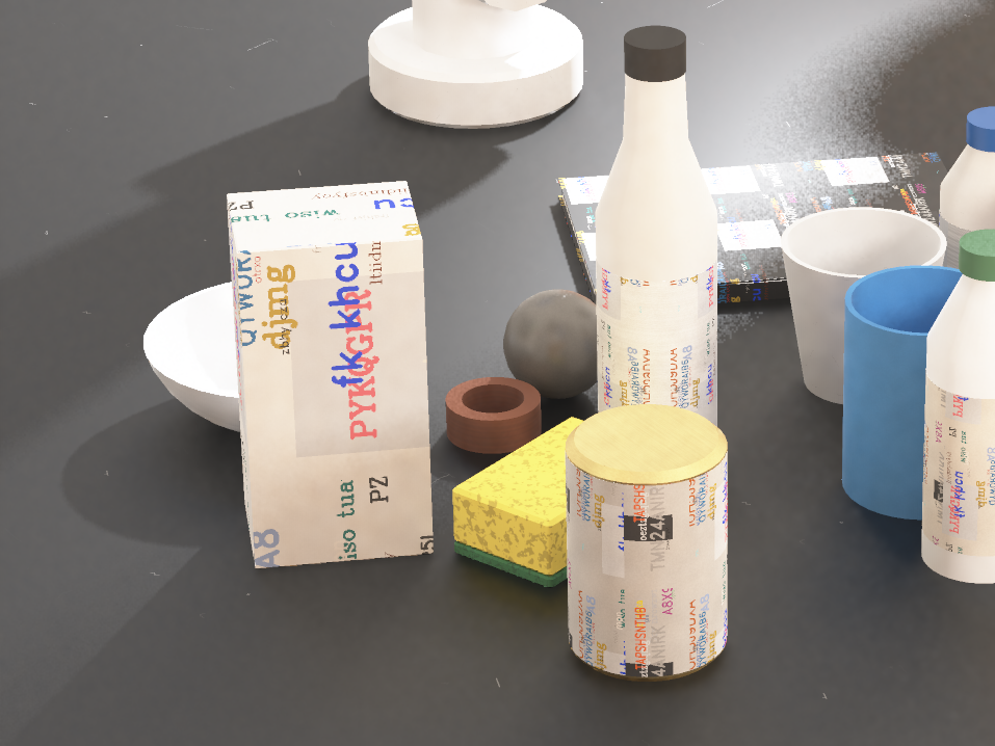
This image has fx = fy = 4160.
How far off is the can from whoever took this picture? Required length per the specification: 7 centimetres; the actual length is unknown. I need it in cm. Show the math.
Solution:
Real size ≈ 12.7 cm
Endpoints: (646, 404), (646, 681)
Size in the image = 681 - 404 = 277 px
Depth = focal length * real size / size in the image = 4160 * 12.7 / 277 = 190.7 cm
